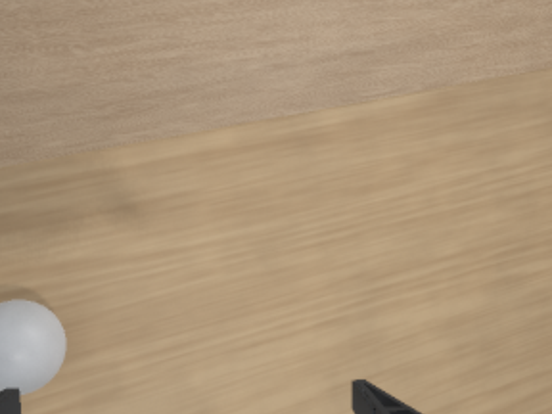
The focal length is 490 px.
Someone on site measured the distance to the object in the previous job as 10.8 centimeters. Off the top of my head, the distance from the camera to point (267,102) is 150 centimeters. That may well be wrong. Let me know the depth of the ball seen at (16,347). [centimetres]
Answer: About 24.9 centimeters.
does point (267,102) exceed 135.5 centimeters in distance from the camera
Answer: No.
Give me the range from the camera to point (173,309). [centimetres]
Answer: About 34 centimeters.
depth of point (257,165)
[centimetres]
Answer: About 37.4 centimeters.
